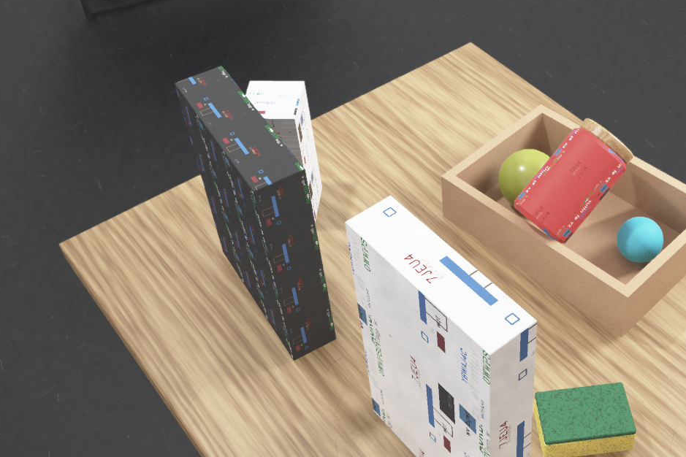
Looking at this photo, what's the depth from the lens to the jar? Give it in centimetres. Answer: 115
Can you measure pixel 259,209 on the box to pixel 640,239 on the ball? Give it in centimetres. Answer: 48.4
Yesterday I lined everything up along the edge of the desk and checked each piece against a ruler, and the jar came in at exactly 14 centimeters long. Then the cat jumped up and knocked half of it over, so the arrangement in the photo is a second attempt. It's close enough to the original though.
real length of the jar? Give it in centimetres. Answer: 14
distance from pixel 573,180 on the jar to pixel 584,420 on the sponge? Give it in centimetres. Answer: 28.4
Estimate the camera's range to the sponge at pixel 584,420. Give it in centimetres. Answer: 102.4
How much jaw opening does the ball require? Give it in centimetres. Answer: 5.6
